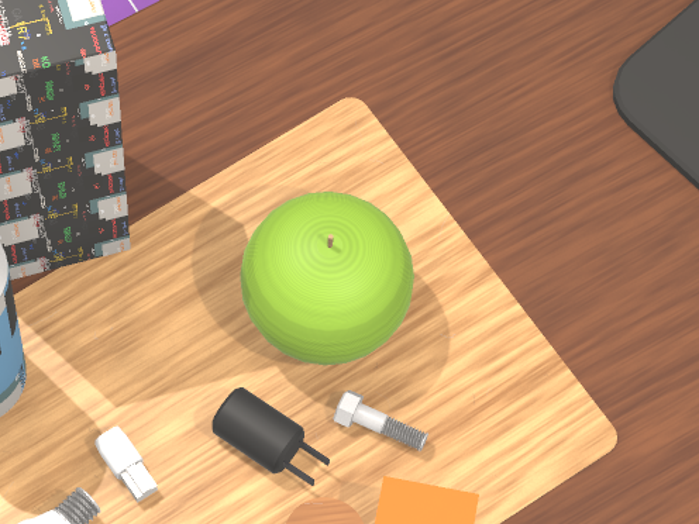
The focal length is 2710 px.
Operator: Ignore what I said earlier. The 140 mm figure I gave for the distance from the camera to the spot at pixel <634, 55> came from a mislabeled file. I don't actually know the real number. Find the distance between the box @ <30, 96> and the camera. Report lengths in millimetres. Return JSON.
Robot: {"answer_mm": 1176}
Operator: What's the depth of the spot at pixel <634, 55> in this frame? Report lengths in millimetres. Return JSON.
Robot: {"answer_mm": 1401}
